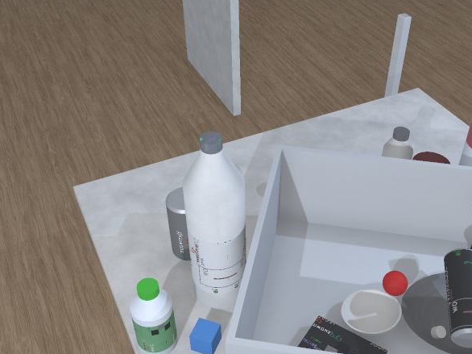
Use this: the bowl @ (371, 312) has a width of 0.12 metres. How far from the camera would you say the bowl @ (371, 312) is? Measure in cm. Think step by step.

Physical size ~ 12.0 cm (given)
Opposite edges: (341, 312), (401, 312)
Size in the image = 401 - 341 = 60 px
Focal length ~ 580 px
Depth = focal length * physical size / size in the image = 580 * 12.0 / 60 = 116.0 cm
